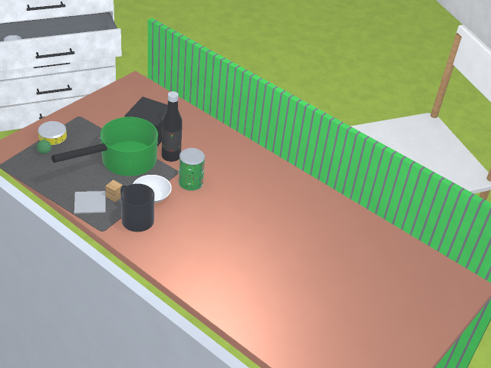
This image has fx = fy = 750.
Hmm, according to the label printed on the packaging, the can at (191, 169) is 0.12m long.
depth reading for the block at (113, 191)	2.05m.
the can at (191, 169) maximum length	0.12m.
